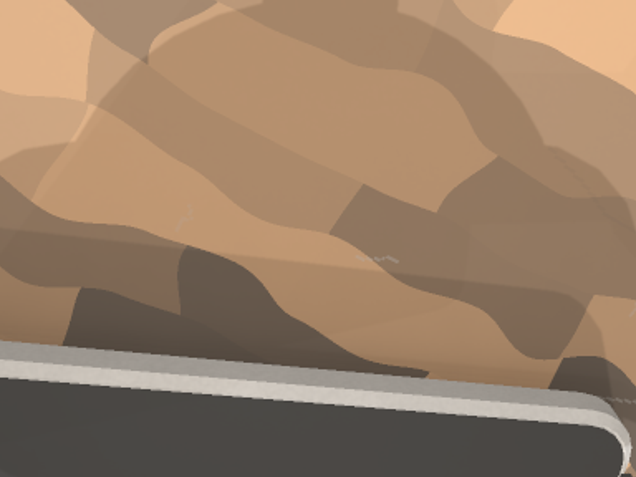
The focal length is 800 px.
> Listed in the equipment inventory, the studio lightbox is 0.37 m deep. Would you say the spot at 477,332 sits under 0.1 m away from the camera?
No.
